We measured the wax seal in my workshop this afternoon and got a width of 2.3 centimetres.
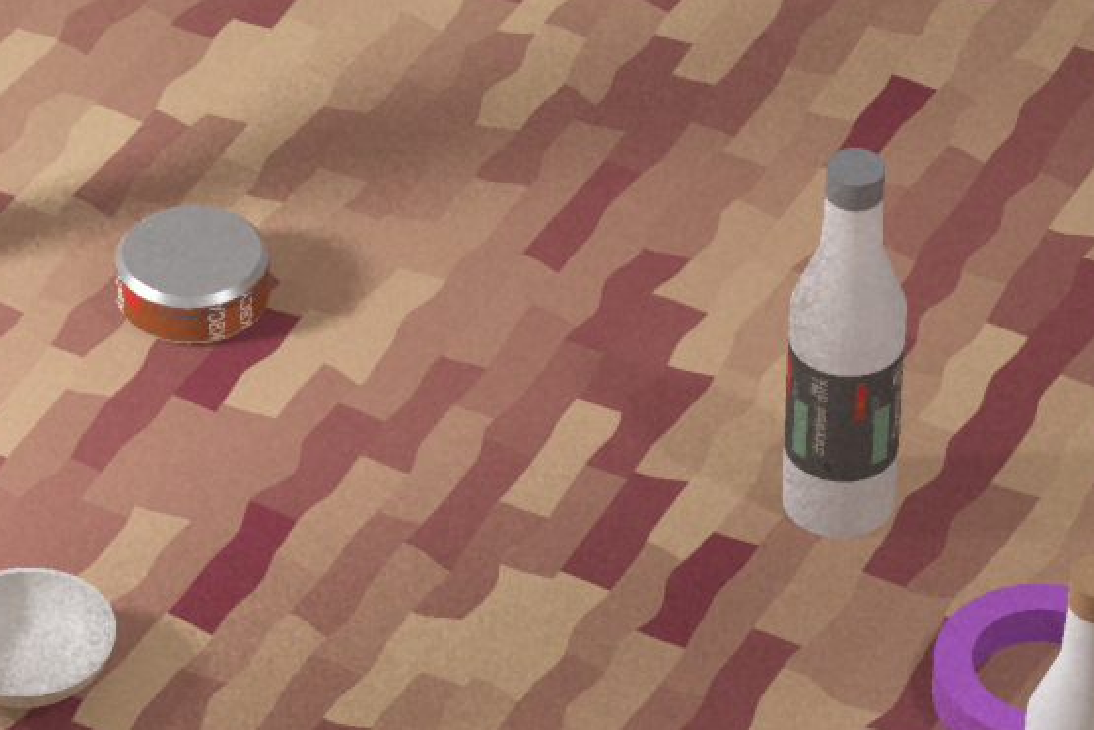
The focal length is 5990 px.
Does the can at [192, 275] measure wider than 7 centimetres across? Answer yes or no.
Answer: Yes
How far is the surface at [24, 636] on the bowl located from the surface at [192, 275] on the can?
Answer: ~26 centimetres
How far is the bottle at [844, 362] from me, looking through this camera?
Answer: I'd estimate 308 centimetres.
